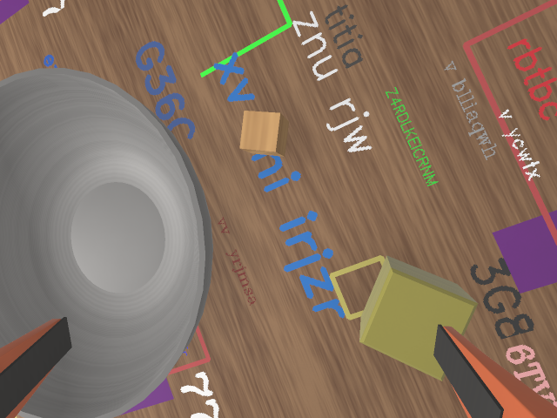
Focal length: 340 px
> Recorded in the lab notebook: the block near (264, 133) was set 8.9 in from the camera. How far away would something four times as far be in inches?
35.6 in
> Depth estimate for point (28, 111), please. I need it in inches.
around 9.8 in
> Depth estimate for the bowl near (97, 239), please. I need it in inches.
around 11.3 in
